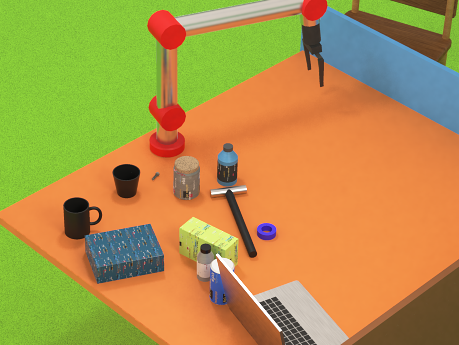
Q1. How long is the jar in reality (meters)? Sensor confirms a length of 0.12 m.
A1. It's 0.12 m, as stated.

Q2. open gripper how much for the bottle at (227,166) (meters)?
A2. 0.06 m wide.

